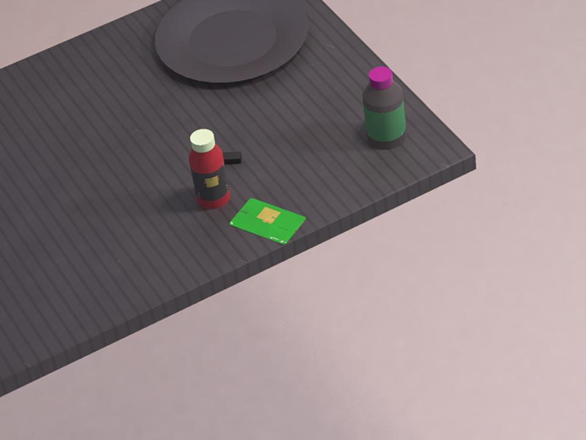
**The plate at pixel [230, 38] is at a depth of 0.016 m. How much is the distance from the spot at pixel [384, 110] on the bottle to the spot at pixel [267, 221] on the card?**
roughly 0.21 m

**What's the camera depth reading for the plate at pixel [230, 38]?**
0.016 m can't be right. It looks like about 2.79 m.

